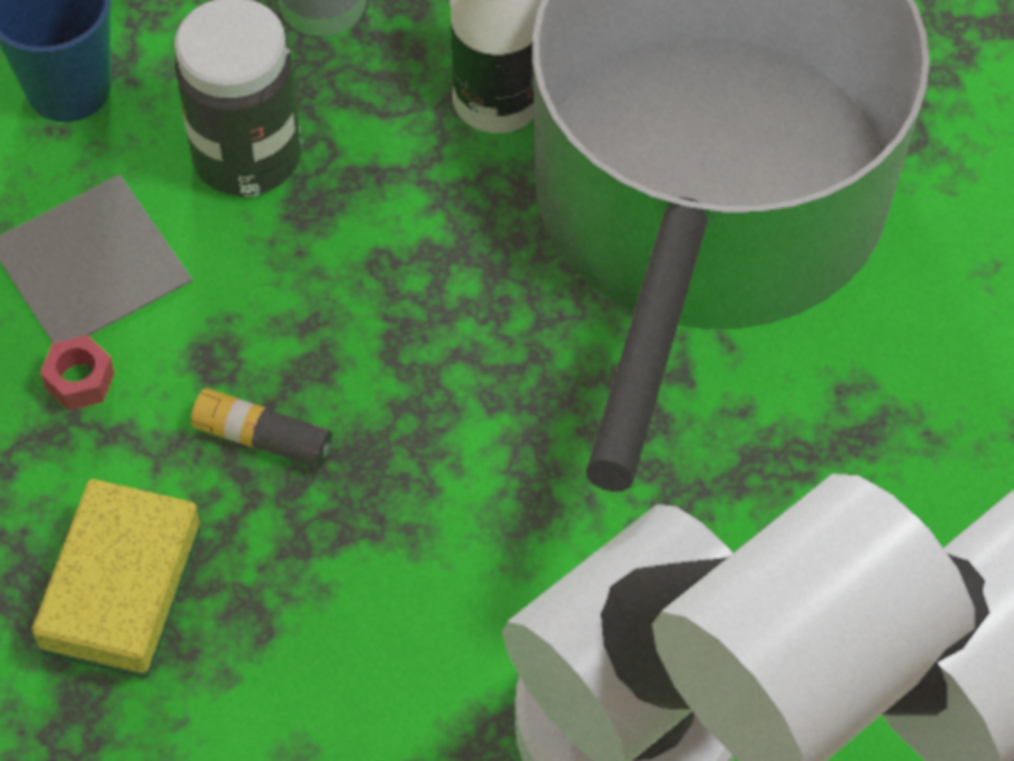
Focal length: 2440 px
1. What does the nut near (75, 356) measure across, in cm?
Around 3.6 centimeters across.
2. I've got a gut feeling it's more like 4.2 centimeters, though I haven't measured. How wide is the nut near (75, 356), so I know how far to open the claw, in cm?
The nut near (75, 356): about 3.6 centimeters.
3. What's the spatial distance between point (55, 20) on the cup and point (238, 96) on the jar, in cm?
That's roughly 16.2 centimeters.
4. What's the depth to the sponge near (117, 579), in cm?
Close to 118.8 centimeters.
